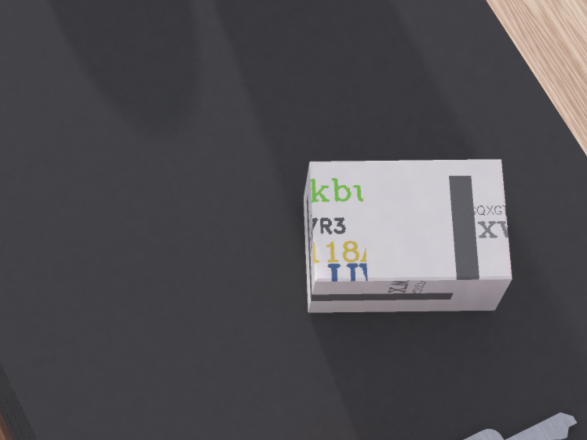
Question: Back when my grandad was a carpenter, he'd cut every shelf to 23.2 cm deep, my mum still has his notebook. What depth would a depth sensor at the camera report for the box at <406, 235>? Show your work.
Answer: Real span ≈ 6.3 cm
Opposite edges: (305, 237), (507, 234)
Apparent span = √((507 - 305)² + (237 - 234)²) = 202 px
Focal length ≈ 1740 px
Distance from the camera = focal length · real span / apparent span = 1740 · 6.3 / 202 = 54.3 cm
